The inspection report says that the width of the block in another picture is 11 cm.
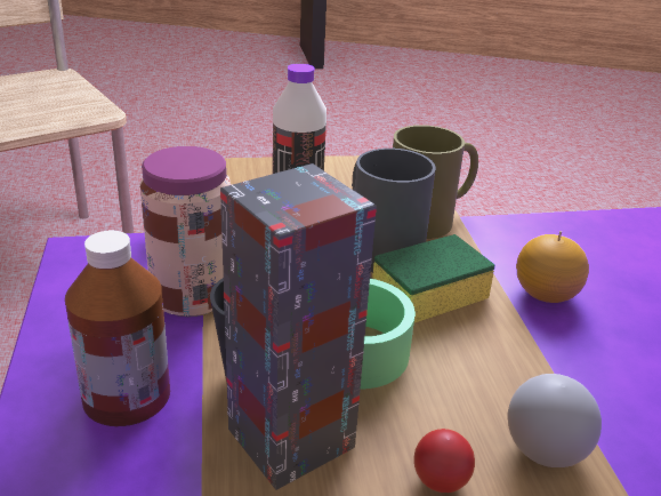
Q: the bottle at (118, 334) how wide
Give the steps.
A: Distance ≈ 51.9 cm
Opposite edges: (70, 332), (163, 324)
Apparent span = sqrt((163 - 70)^2 + (332 - 324)^2) = 93 px
Focal length ≈ 720 px
Physical span = distance * apparent span / focal length = 51.9 * 93 / 720 = 6.7 cm
